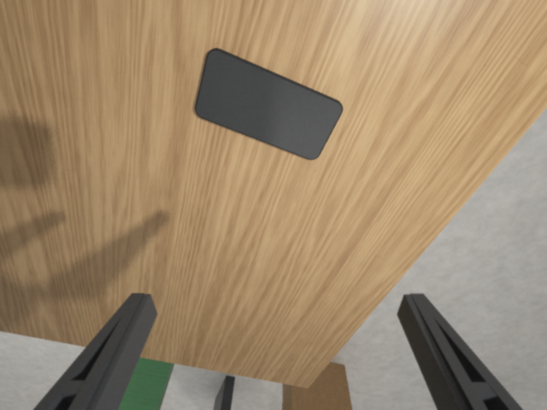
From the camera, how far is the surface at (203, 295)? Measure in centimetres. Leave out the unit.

51.3

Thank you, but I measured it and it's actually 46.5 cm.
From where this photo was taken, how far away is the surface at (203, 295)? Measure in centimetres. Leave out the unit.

46.5

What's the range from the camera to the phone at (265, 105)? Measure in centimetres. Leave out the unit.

28.2

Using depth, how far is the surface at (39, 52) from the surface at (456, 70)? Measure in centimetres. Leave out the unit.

39.8

